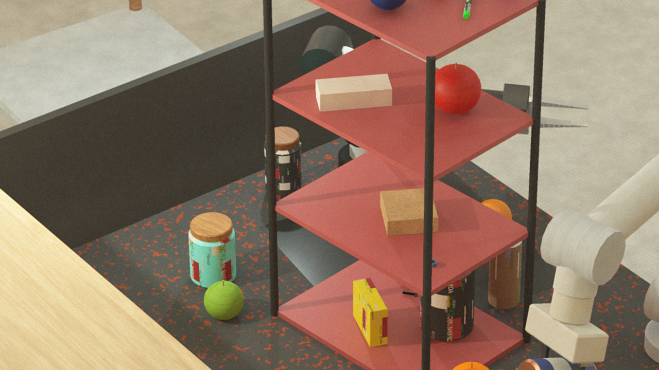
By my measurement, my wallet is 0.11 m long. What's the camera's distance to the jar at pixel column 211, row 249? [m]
About 4.4 m
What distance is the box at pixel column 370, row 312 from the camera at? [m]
About 4.26 m
